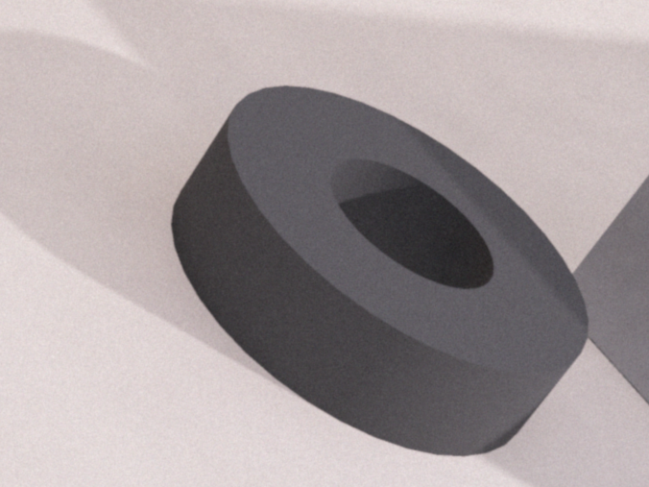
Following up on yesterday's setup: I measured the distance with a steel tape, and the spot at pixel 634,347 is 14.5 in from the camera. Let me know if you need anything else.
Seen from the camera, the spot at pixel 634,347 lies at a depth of 14.5 in.
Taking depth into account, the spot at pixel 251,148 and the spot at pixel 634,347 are 3.6 in apart.
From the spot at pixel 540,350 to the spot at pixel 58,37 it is 4.1 in.
